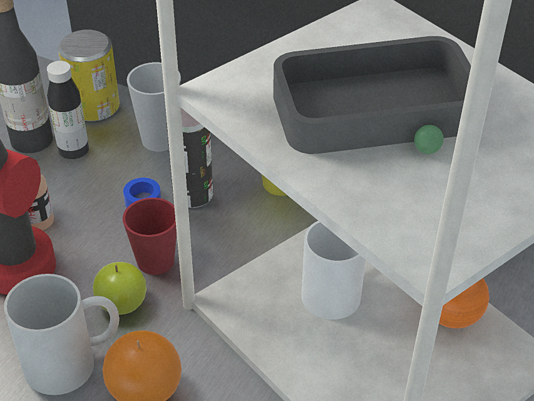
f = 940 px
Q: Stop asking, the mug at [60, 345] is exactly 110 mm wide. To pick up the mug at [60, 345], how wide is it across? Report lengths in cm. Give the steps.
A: Actual span ≈ 11.0 cm (as stated)
There's nothing to calculate: the width is 11.0 cm.
